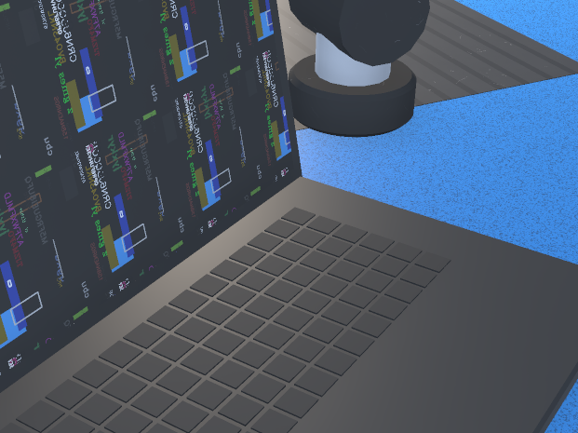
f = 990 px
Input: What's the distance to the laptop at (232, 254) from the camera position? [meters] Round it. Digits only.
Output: 0.6
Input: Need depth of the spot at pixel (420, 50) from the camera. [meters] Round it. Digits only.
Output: 0.93
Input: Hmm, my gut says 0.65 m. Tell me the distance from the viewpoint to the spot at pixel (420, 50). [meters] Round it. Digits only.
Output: 0.93
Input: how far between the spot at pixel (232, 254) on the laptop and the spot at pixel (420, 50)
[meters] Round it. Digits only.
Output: 0.41
